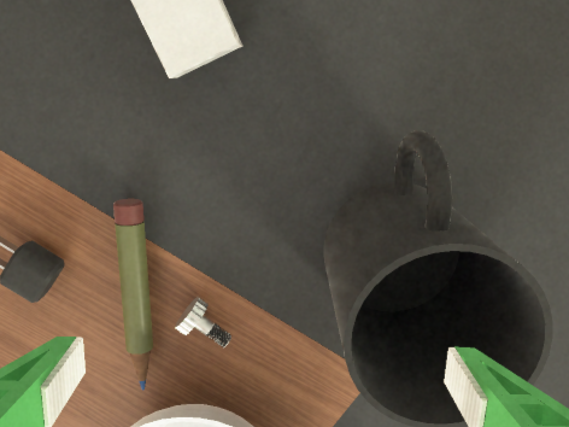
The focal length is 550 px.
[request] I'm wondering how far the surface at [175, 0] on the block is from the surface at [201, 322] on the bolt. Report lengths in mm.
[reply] 180 mm
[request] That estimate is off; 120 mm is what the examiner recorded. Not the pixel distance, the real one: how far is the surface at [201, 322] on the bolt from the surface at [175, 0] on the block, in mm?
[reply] 120 mm
